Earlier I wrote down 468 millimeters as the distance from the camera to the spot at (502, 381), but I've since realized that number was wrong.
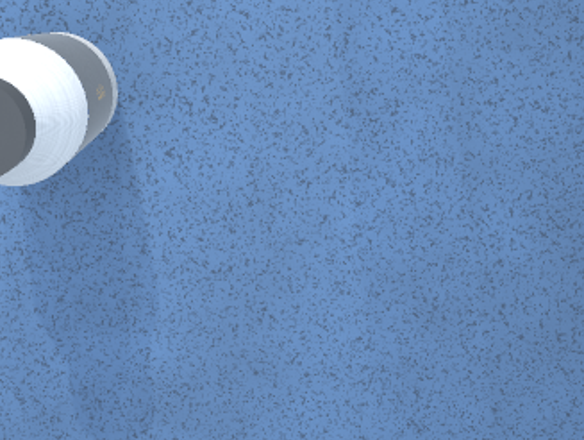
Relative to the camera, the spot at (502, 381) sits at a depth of 416 millimeters.
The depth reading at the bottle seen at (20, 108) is 247 millimeters.
